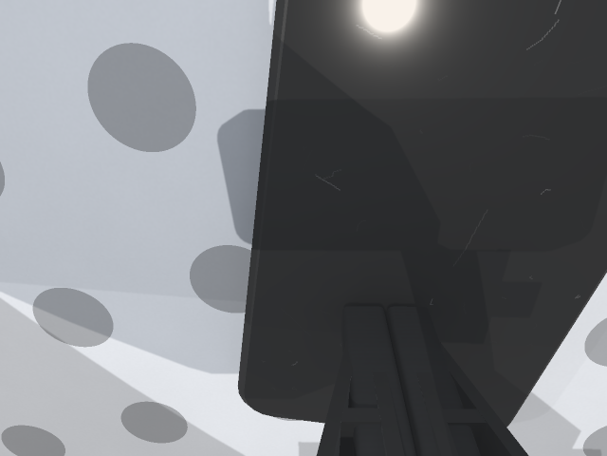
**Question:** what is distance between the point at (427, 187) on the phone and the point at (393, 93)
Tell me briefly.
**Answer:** 20 millimeters

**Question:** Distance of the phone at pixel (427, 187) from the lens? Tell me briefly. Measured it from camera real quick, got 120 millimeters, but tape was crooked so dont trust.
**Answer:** Looks like 83 millimeters.

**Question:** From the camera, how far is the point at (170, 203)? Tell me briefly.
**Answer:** 97 millimeters.

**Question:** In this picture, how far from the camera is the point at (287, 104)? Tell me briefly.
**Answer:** The depth is 76 millimeters.

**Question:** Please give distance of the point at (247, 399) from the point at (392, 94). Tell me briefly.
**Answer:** I get 88 millimeters.

